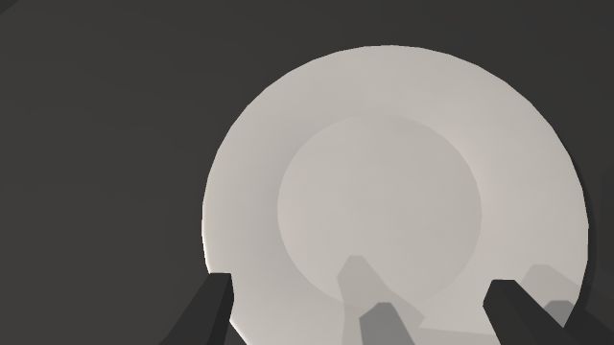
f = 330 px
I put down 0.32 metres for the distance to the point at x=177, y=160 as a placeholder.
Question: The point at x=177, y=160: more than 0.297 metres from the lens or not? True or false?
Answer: false

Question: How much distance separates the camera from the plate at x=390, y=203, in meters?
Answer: 0.198

